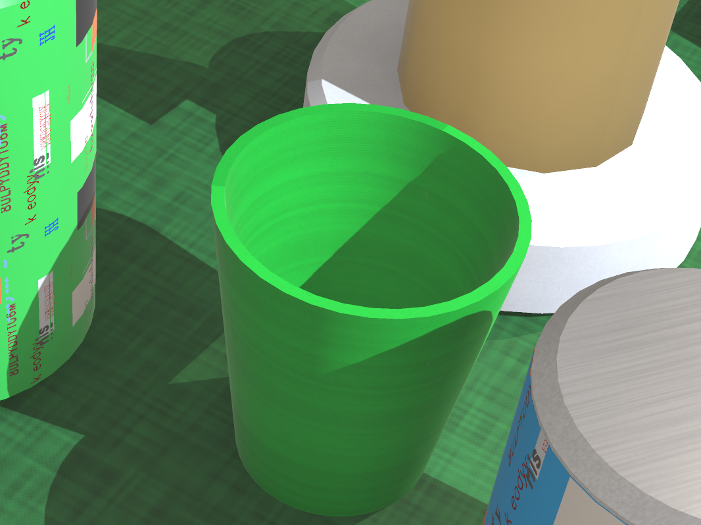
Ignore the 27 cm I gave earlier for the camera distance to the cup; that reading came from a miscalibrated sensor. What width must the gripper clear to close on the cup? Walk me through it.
Distance ≈ 34.6 cm
Opposite edges: (224, 321), (507, 292)
Span in the image = √((507 − 224)² + (321 − 292)²) = 284 px
Focal length ≈ 1510 px
Actual span = distance × span in the image ÷ focal length = 34.6 × 284 ÷ 1510 = 6.5 cm
